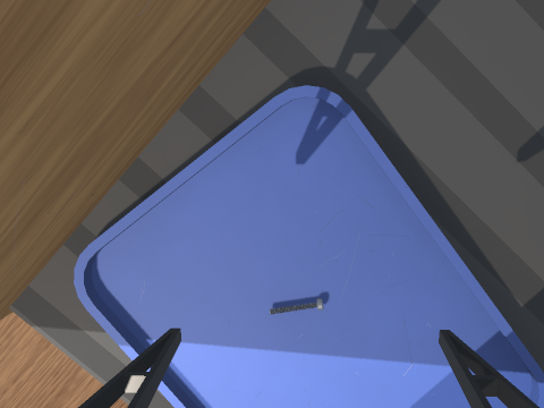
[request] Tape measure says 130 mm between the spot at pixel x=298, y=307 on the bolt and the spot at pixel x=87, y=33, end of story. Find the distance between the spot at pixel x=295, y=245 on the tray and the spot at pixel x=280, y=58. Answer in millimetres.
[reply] It comes to 73 mm.
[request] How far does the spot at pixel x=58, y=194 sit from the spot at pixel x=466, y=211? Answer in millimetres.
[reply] I get 145 mm.
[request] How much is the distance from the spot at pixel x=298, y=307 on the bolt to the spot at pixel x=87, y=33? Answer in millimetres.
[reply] Straight line: 130 mm.
